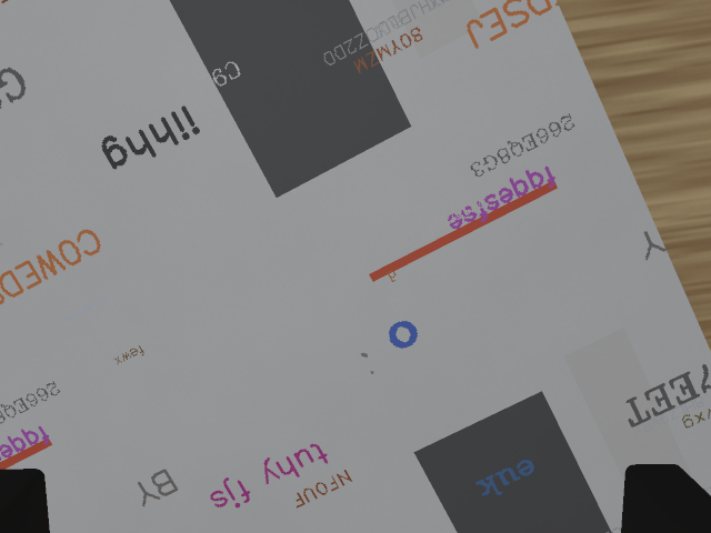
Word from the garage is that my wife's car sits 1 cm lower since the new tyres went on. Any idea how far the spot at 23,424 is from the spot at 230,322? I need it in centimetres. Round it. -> Approx. 6 cm
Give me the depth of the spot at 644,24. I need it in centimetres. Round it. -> Approx. 17 cm
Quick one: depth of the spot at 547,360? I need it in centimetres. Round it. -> Approx. 18 cm
